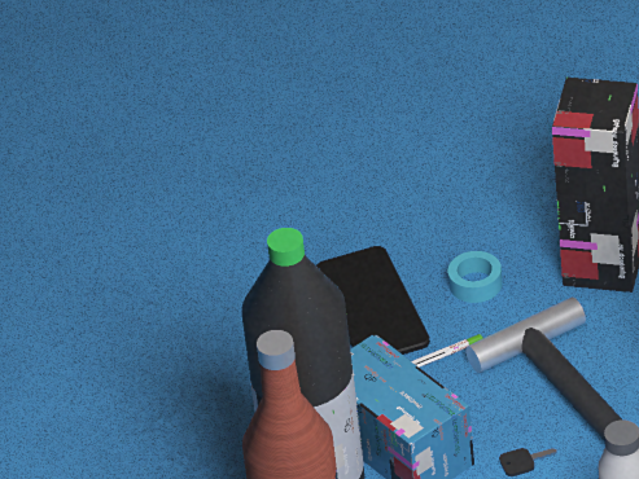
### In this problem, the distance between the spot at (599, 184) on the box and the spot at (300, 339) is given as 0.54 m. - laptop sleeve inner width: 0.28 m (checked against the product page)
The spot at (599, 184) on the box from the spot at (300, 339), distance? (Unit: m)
0.54 m

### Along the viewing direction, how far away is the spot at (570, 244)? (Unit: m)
about 5.89 m

